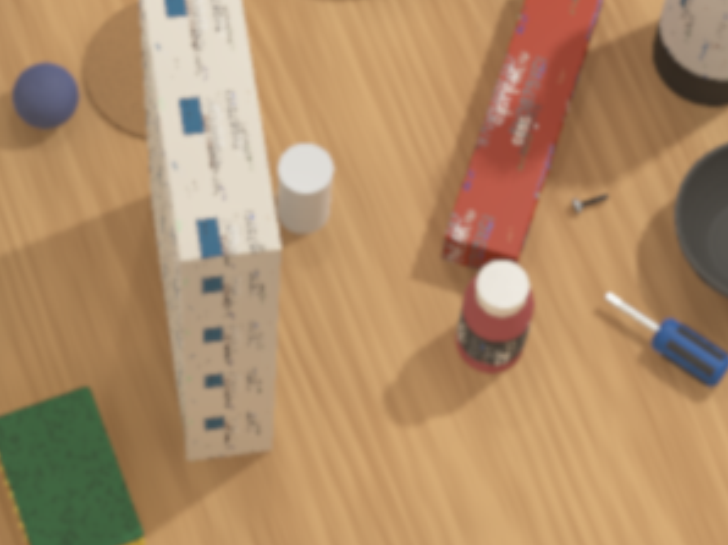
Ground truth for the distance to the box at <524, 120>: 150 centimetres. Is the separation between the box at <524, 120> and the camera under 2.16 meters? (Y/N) Y
